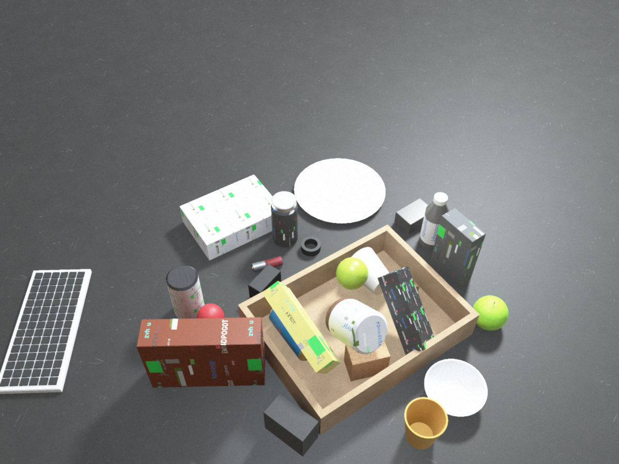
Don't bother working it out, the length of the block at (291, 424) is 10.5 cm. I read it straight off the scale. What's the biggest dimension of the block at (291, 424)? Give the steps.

Actual size = 10.5 cm (as stated)
So the length is 10.5 cm.
